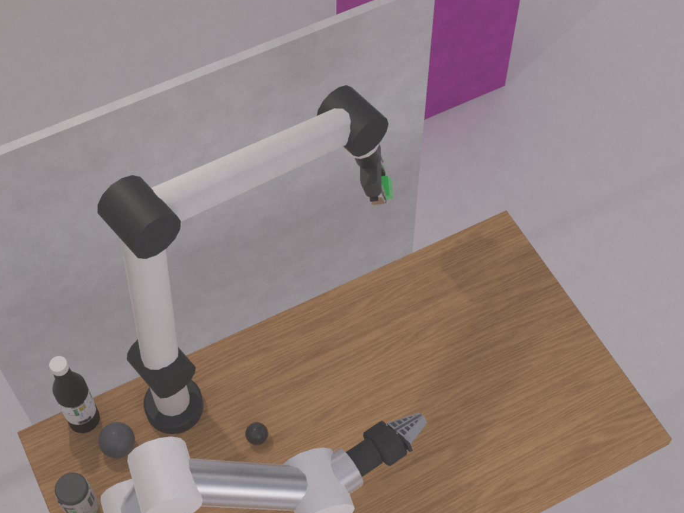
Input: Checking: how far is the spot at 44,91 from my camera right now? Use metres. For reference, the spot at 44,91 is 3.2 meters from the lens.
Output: 3.2 meters.
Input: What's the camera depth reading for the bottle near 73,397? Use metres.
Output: About 1.73 meters.
